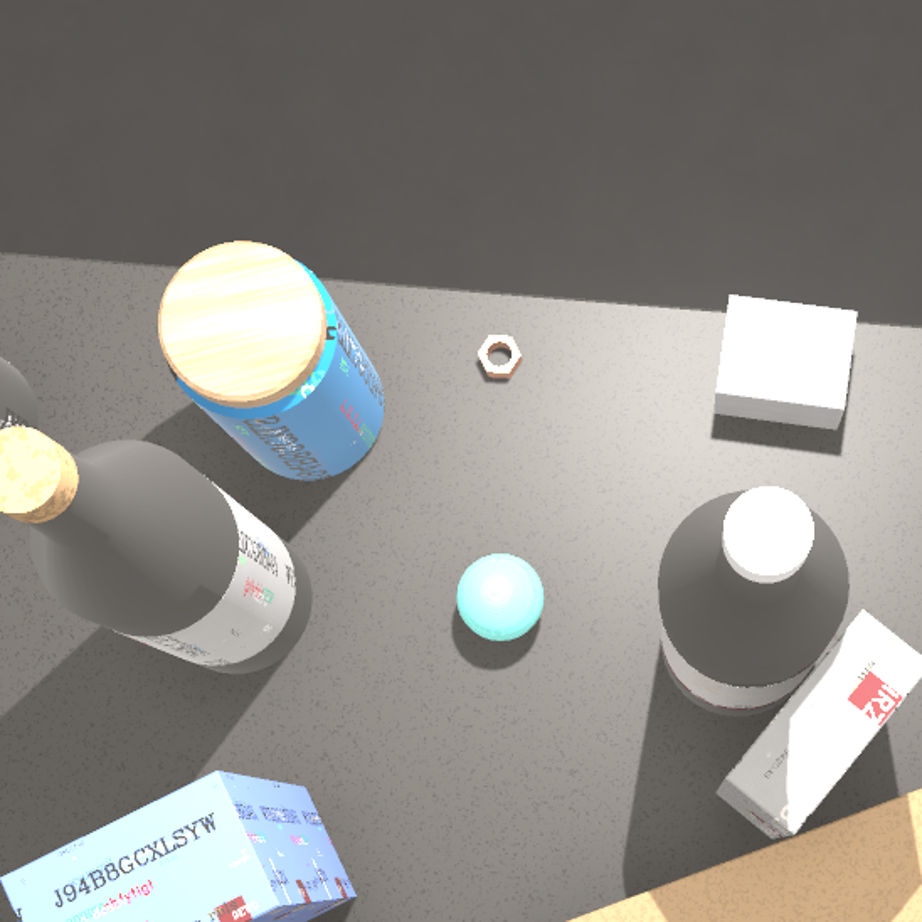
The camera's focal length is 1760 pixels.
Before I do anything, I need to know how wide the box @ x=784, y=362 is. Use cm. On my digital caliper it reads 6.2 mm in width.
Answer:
It looks closer to 6.2 cm, so I'd double-check that 6.2 mm.
